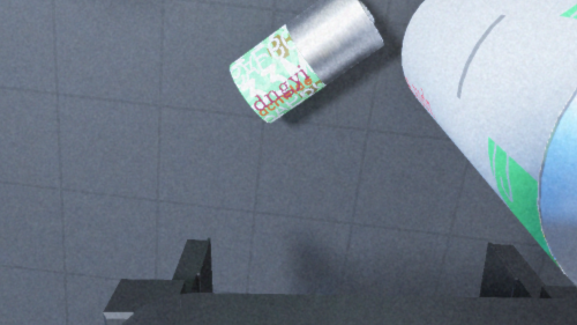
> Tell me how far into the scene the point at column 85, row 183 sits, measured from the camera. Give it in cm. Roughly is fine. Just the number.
22
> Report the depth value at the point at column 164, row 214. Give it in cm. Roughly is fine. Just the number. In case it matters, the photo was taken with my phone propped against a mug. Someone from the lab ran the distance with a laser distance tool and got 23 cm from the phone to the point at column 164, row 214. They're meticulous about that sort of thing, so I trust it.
23
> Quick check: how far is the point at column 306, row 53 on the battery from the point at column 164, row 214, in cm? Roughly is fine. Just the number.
10
